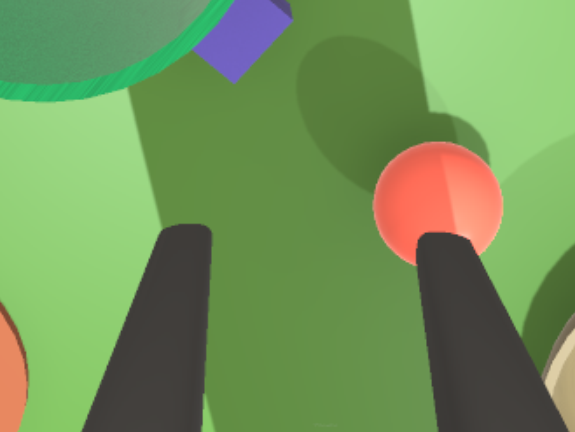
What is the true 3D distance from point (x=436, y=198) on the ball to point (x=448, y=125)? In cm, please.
3.1 cm.
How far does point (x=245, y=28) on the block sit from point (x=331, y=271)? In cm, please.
7.9 cm.
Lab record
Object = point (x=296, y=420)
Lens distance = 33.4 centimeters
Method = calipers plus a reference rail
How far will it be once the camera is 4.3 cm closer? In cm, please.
29.1 cm.
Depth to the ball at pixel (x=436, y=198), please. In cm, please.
27.1 cm.
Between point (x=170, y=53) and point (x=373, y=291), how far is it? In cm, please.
15.3 cm.
